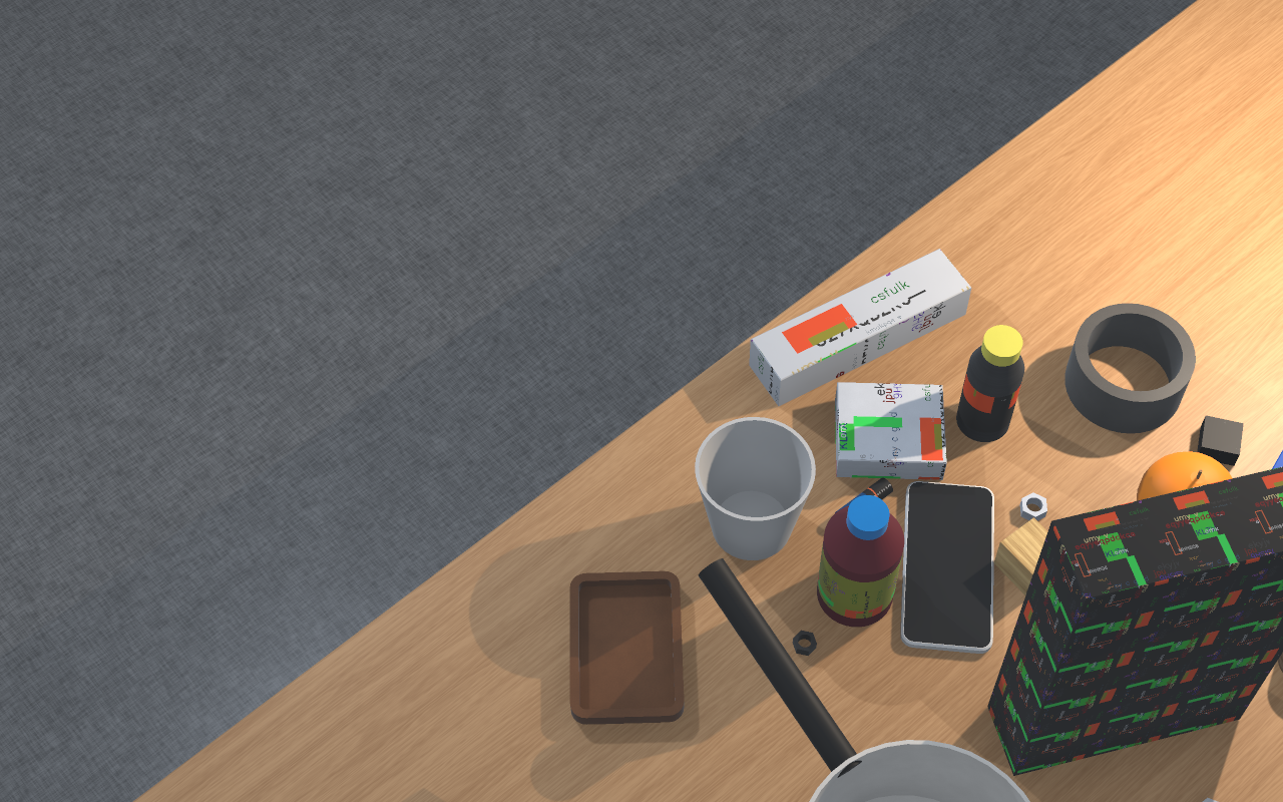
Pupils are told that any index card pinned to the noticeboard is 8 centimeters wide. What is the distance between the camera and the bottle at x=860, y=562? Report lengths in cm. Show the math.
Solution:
Physical size ≈ 5.8 cm
Edge pixels: (821, 554), (899, 566)
Size in pixels = sqrt((899 - 821)^2 + (566 - 554)^2) = 79 px
Focal length ≈ 1870 px
Depth = focal length * physical size / size in pixels = 1870 * 5.8 / 79 = 137.3 cm
